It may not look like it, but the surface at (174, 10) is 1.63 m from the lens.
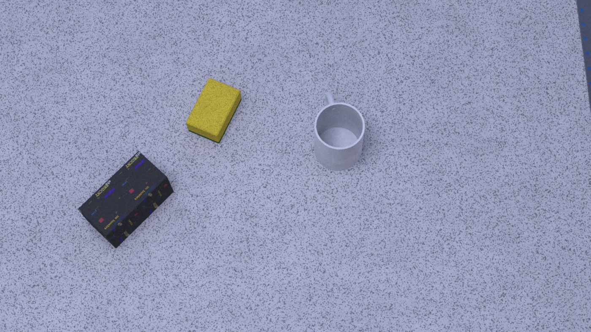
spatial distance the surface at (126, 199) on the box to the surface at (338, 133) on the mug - 0.36 m.
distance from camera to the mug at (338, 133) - 1.55 m.
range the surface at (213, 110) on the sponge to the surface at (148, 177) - 0.16 m.
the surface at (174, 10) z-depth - 1.63 m.
